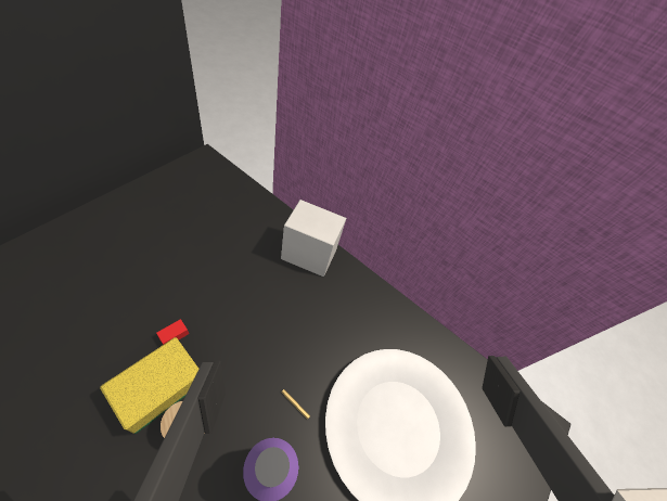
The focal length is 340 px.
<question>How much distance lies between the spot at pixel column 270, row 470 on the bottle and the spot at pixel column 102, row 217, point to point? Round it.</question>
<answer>Approximately 0.46 m</answer>
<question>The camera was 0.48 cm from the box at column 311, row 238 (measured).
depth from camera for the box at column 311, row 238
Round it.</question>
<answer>It looks closer to 0.48 m, so I'd double-check that 0.48 cm.</answer>
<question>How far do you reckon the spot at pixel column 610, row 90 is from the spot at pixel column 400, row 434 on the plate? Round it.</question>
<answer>Approximately 0.48 m</answer>
